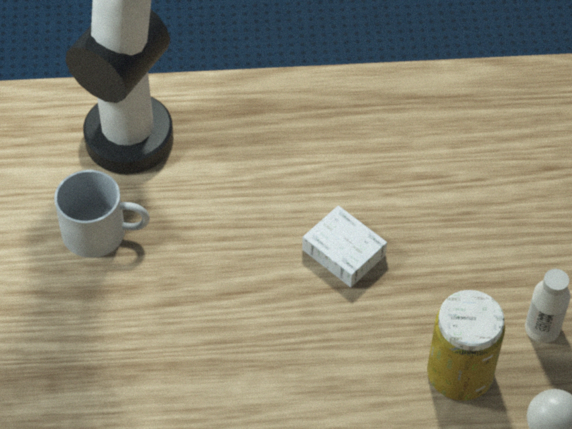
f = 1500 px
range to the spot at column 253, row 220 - 1.99 meters
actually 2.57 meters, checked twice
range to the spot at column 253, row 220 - 2.57 meters
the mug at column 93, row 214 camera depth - 2.57 meters
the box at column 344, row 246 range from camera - 2.49 meters
